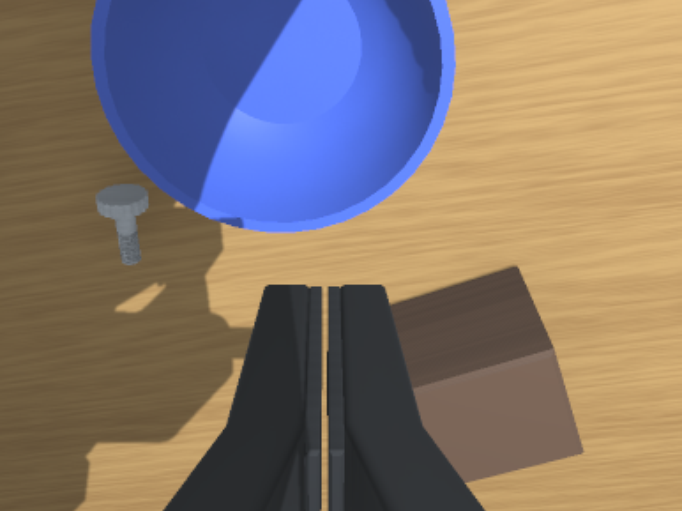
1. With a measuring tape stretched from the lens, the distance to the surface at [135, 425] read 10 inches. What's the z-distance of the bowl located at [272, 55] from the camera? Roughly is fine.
~7 inches.
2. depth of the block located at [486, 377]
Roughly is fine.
~7 inches.
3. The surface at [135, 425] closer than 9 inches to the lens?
No.
